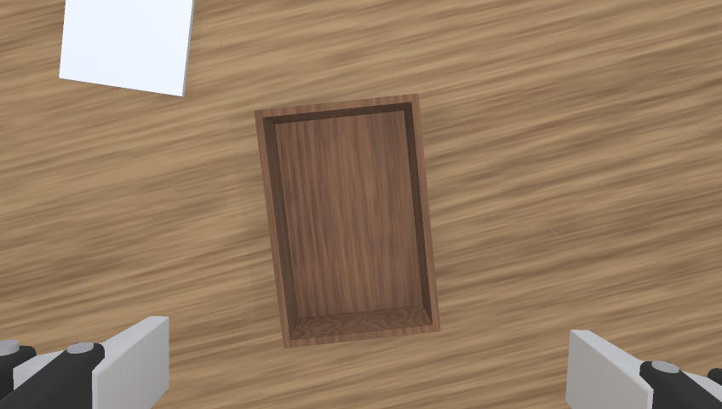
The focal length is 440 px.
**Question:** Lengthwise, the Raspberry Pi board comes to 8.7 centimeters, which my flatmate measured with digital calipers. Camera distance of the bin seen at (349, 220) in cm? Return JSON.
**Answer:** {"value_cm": 39.4}

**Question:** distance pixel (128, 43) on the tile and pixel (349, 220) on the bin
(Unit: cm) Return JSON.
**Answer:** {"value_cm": 24.1}

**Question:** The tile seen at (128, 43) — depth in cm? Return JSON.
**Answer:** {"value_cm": 37.6}

